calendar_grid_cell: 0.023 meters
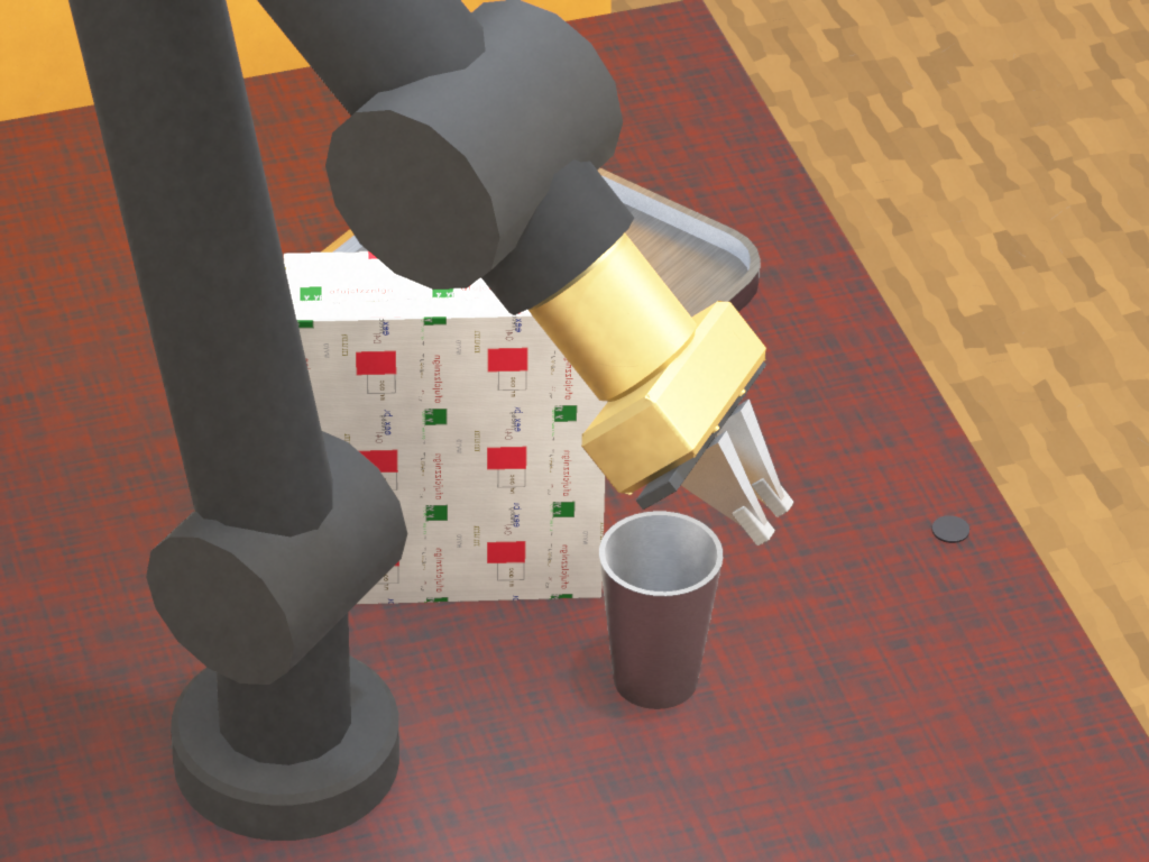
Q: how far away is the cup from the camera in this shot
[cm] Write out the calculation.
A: True size ≈ 5.7 cm
Endpoints: (606, 610), (711, 610)
Size in pixels = 711 - 606 = 105 px
Focal length ≈ 4000 px
Depth = focal length * true size / size in pixels = 4000 * 5.7 / 105 = 217.1 cm
